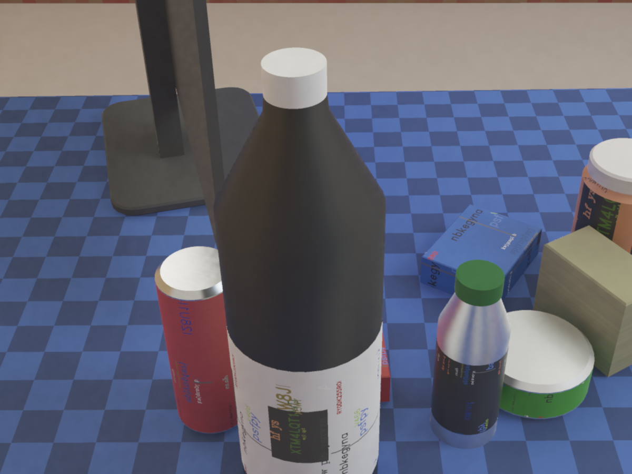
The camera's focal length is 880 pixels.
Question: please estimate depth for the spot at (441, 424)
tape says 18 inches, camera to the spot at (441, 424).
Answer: 18 inches

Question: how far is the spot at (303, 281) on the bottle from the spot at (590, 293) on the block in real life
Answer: about 9 inches

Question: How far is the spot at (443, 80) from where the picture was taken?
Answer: about 83.2 inches

